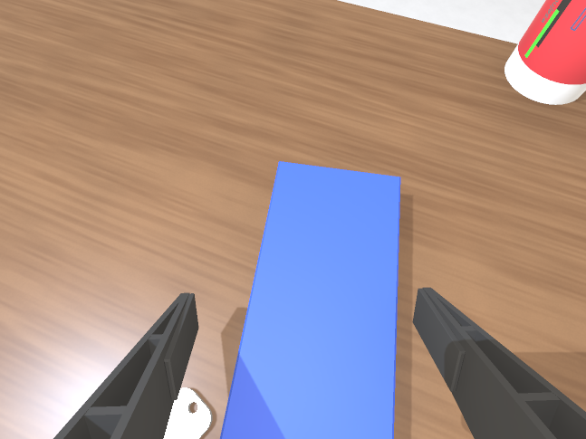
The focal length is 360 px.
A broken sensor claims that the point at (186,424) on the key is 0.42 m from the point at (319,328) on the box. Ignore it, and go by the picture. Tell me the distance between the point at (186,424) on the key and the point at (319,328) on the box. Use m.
0.06 m

